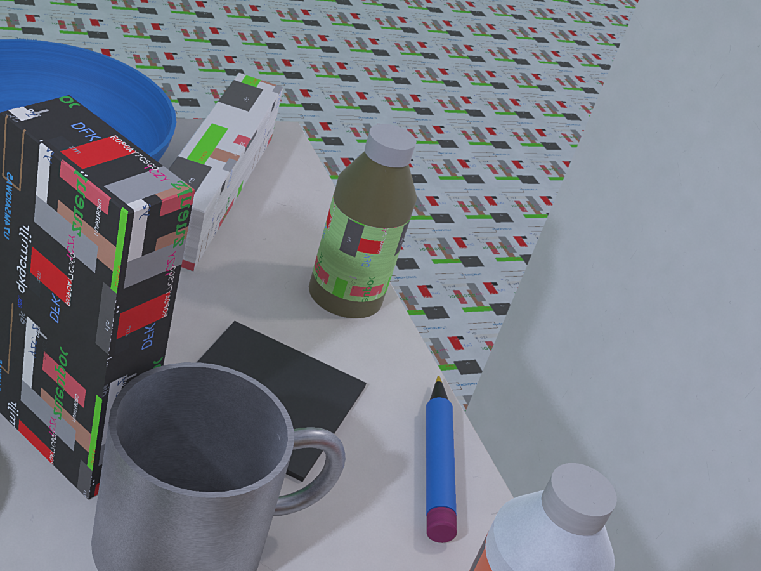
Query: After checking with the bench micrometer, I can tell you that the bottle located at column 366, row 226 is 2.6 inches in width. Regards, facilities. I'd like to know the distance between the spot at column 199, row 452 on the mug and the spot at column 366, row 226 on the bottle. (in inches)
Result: 9.7
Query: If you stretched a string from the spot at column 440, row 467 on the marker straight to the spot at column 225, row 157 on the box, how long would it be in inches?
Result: 14.1
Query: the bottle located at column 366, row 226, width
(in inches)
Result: 2.6
